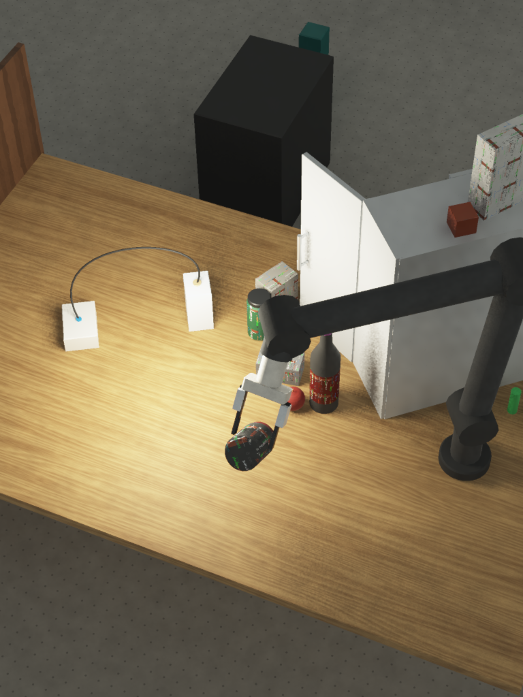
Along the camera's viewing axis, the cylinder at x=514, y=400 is 3.35 metres out.
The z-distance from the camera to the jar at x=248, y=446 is 2.98 metres.
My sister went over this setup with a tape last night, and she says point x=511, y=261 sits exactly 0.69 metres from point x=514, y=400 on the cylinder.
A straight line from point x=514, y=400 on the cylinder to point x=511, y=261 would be 0.69 metres long.
